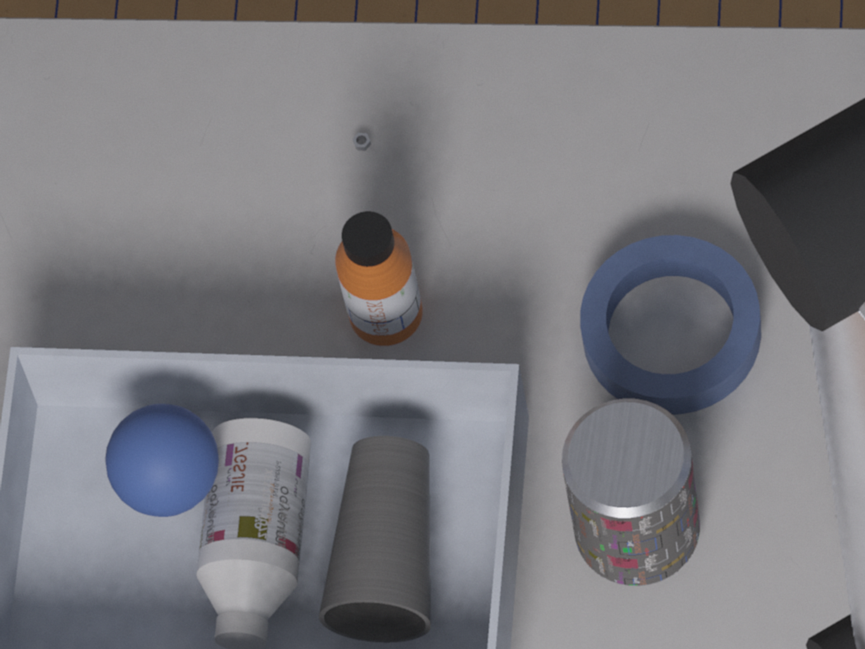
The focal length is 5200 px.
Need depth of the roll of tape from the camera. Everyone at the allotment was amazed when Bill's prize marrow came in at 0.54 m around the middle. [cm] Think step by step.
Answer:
Physical size: about 10.7 cm
Endpoints: (582, 339), (759, 310)
Apparent size = sqrt((759 - 582)^2 + (339 - 310)^2) = 179 px
Depth = focal length * physical size / apparent size = 5200 * 10.7 / 179 = 310.8 cm
